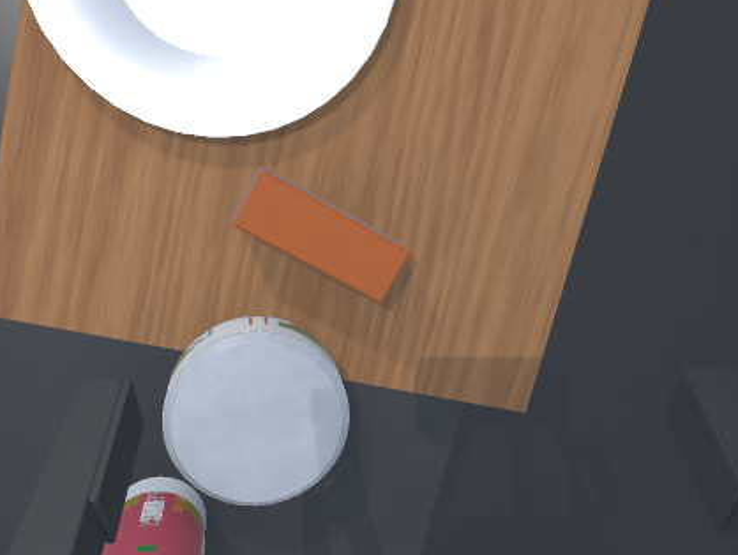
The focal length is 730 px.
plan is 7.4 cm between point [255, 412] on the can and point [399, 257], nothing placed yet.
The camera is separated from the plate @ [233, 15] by 32.1 cm.
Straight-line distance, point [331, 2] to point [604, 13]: 13.3 cm.
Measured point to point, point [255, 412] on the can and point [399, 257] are 9.5 cm apart.
